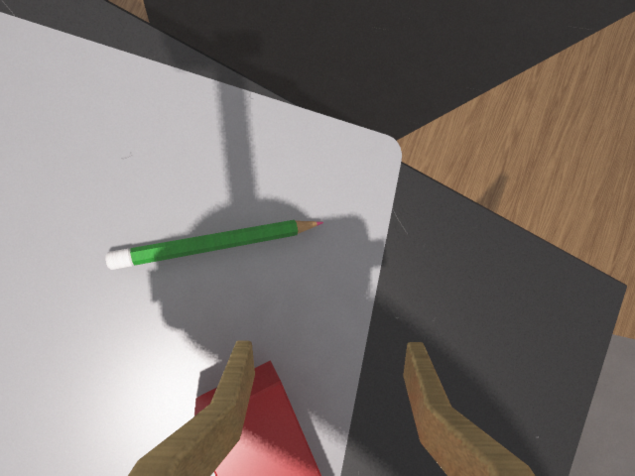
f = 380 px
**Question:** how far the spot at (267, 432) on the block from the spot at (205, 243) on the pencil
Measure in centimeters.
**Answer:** About 9.8 cm.

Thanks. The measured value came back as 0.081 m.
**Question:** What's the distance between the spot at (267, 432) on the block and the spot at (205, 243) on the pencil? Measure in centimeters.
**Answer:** 8.1 cm.

